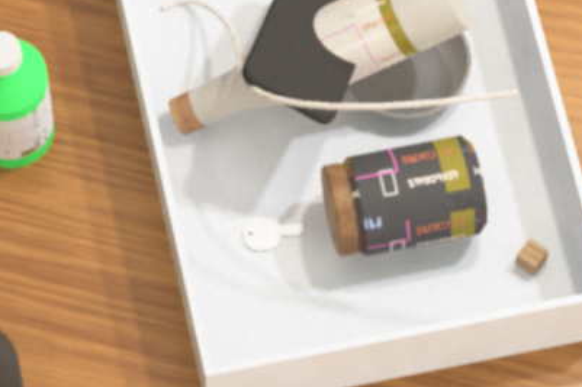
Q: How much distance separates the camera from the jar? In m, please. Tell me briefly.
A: I'd estimate 2.67 metres.
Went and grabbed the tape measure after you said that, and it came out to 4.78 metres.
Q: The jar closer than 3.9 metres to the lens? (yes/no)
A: No.
